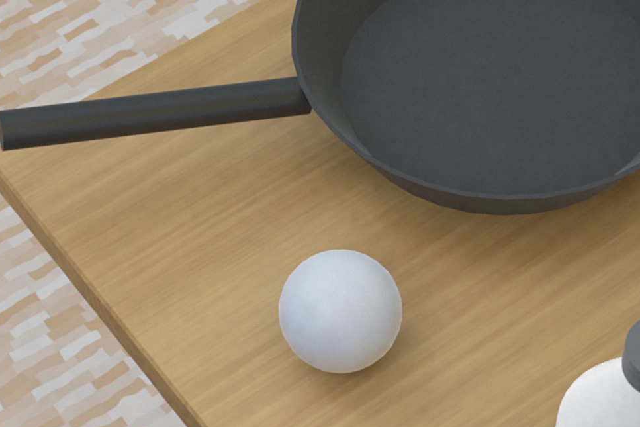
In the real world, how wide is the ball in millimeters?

Approximately 61 millimetres.

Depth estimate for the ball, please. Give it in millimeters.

Depth: 791 millimetres.

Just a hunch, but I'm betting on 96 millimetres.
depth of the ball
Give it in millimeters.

Roughly 791 millimetres.

